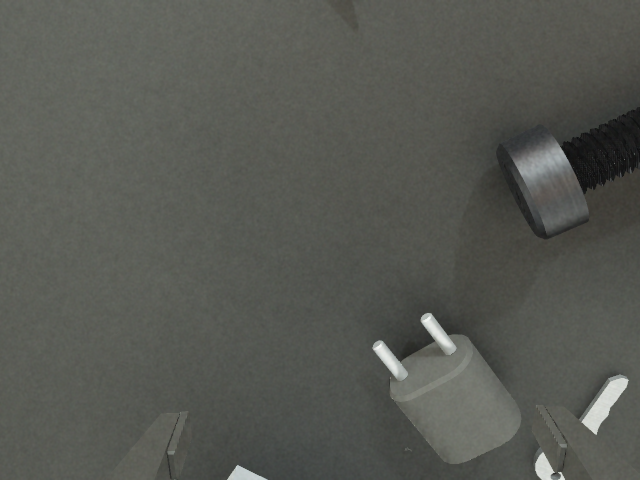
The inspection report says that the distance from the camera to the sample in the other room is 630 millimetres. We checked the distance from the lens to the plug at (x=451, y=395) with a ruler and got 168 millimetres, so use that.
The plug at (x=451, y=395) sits 168 millimetres from the camera.
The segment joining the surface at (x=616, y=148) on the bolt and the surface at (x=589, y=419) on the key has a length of 104 millimetres.
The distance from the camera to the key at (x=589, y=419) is 191 millimetres.
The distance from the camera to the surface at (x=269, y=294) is 185 millimetres.
